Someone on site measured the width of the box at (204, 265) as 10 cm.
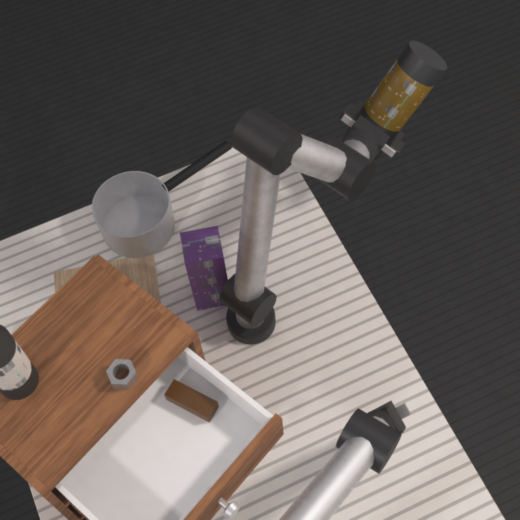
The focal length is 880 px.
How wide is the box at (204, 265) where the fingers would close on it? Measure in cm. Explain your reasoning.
True size = 10.0 cm, as given
No estimate is needed, so the answer is 10.0 cm.
